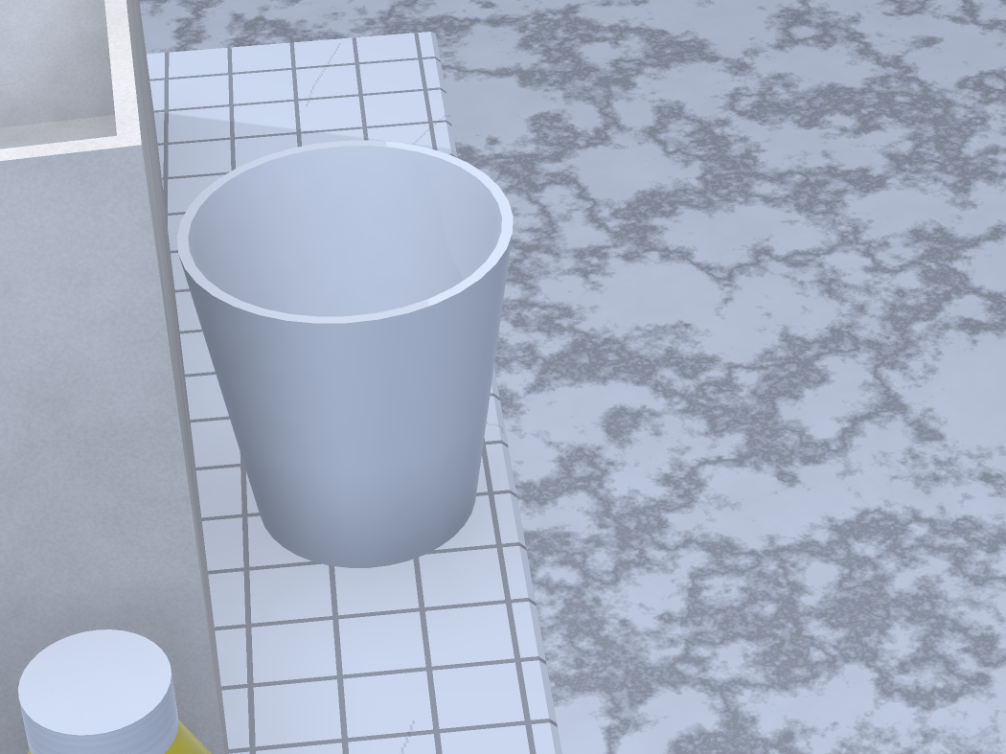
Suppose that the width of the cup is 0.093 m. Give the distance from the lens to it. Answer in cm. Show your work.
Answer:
True span = 9.3 cm (from the question)
Edges: (223, 393), (501, 307)
Span in pixels = sqrt((501 - 223)^2 + (393 - 307)^2) = 291 px
Focal length ≈ 2450 px
Depth = focal length * true span / span in pixels = 2450 * 9.3 / 291 = 78.3 cm
